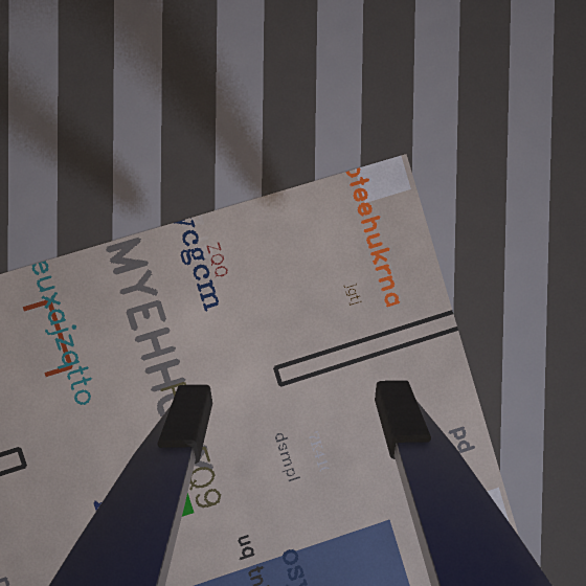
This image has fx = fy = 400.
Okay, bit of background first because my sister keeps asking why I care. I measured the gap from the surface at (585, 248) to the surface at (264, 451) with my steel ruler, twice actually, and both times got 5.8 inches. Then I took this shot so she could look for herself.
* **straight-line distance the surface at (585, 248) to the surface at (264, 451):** 5.8 inches
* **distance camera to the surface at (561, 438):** 6.1 inches
